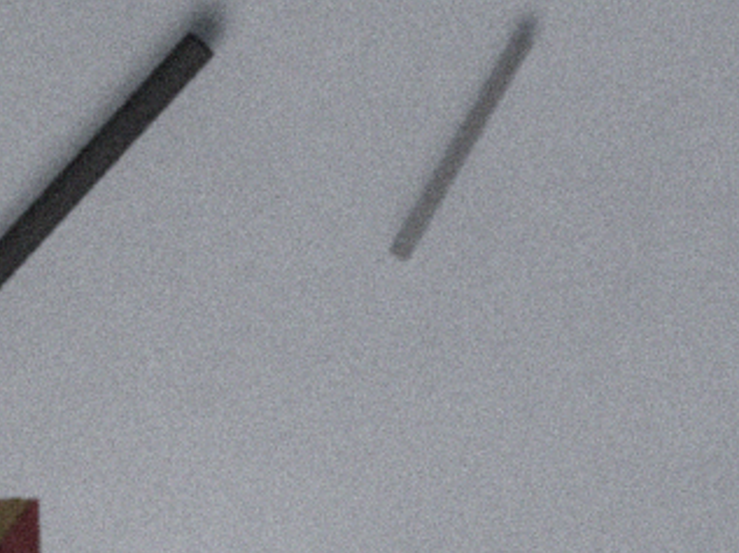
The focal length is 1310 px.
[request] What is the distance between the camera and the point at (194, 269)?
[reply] 0.255 m
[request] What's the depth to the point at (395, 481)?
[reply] 0.264 m
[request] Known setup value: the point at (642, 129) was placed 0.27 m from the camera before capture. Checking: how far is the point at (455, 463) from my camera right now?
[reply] 0.288 m
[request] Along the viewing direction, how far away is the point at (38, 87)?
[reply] 0.269 m
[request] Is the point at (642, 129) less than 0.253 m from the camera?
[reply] No
